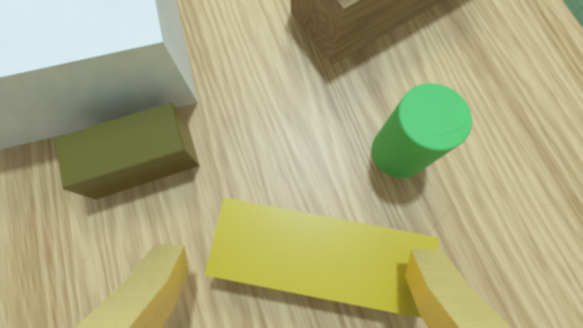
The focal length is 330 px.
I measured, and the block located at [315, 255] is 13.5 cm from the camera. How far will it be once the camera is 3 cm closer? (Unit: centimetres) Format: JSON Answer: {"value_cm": 10.5}
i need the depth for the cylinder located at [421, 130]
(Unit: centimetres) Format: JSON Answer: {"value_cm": 12.5}
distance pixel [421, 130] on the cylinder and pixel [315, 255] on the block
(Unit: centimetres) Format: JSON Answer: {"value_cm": 6.5}
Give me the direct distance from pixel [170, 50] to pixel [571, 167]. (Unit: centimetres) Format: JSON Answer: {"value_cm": 20.3}
